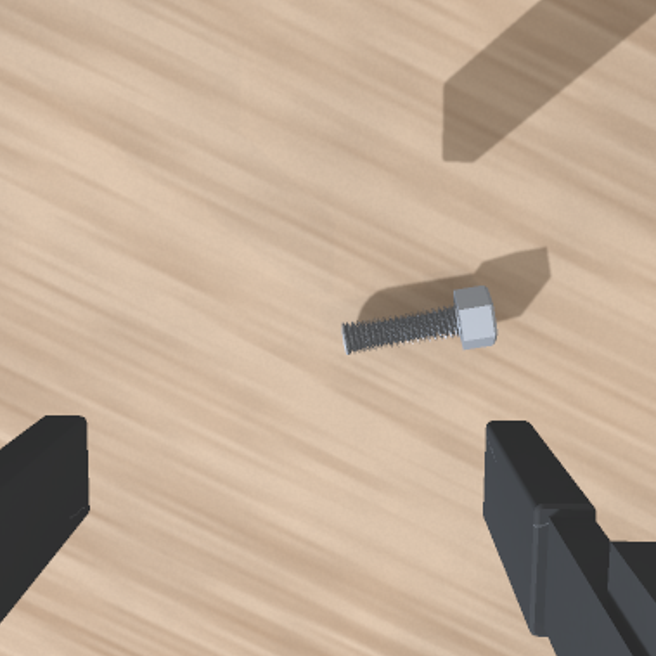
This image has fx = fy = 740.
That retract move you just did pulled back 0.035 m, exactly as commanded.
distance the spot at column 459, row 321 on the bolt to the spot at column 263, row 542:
0.077 m
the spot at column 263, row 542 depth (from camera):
0.193 m
